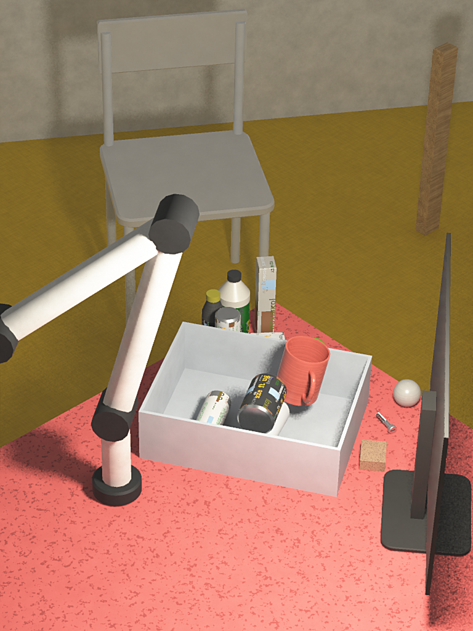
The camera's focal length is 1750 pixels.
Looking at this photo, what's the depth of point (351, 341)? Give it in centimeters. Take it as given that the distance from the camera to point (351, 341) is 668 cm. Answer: 668 cm
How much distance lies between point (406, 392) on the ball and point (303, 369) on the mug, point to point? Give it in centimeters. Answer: about 34 cm
